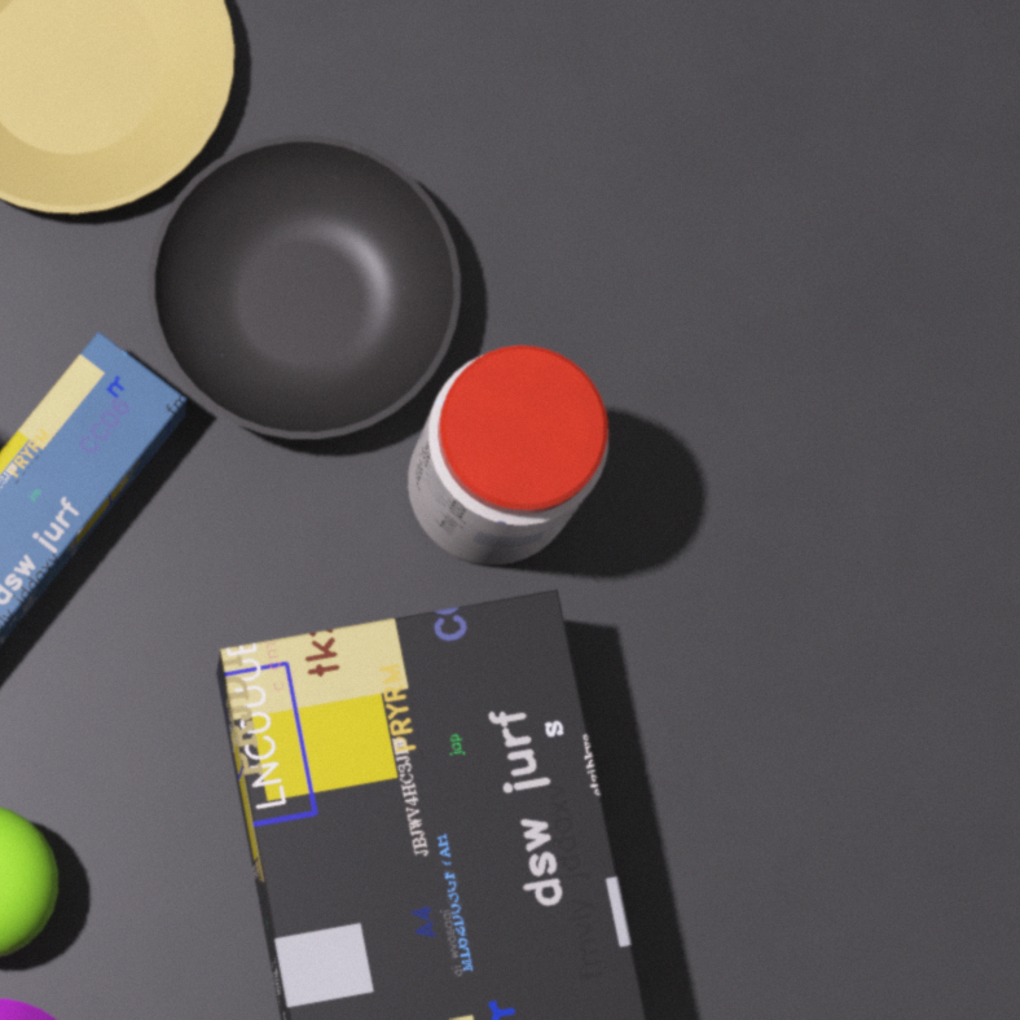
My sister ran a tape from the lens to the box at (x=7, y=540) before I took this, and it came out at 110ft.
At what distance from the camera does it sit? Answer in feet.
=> That 110ft doesn't fit this picture. I'd estimate 4.4ft.
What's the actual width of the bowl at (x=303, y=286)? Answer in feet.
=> around 0.4ft
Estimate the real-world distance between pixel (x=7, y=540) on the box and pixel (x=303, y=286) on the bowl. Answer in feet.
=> around 0.6ft
